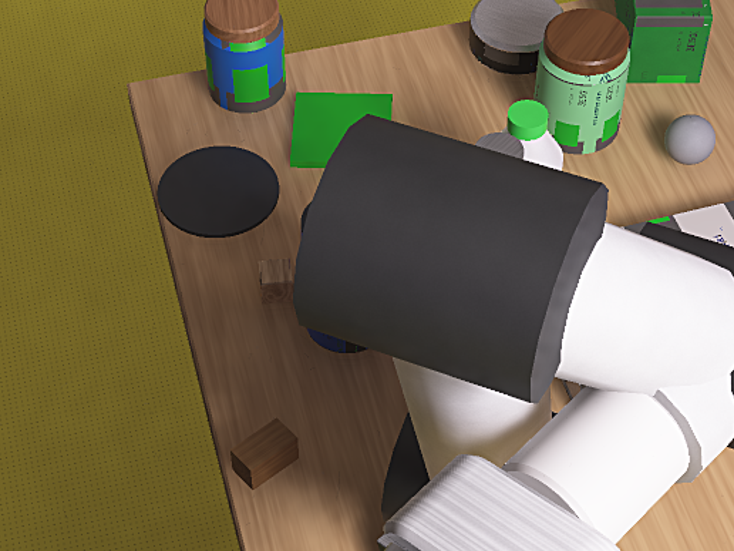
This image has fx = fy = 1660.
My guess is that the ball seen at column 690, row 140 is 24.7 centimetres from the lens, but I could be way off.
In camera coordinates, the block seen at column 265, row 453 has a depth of 119.2 centimetres.
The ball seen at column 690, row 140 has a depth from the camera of 138.3 centimetres.
